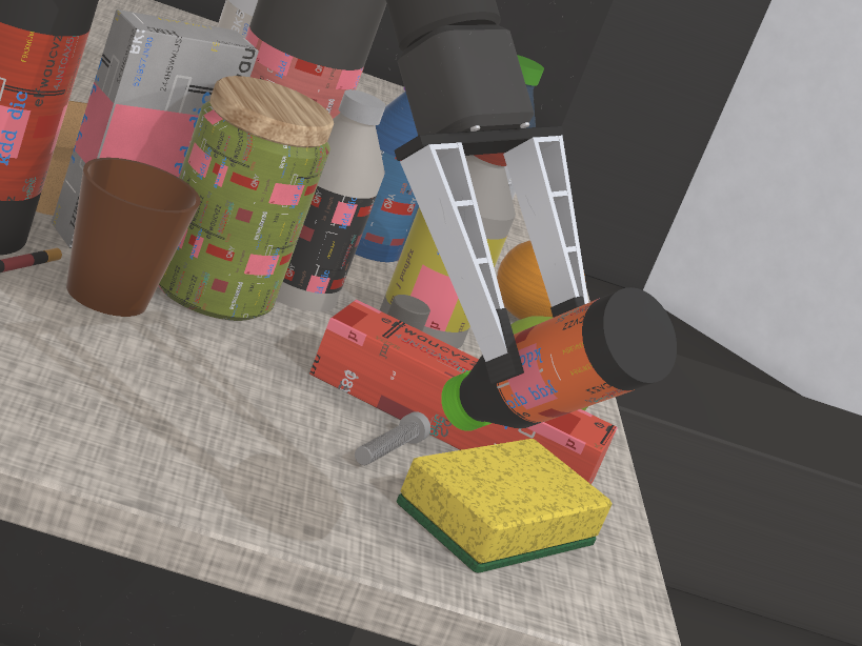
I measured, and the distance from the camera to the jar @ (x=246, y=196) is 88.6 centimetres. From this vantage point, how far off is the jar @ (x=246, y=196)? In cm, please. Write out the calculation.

Distance ≈ 88.6 cm (as stated)
Answer: 88.6 cm
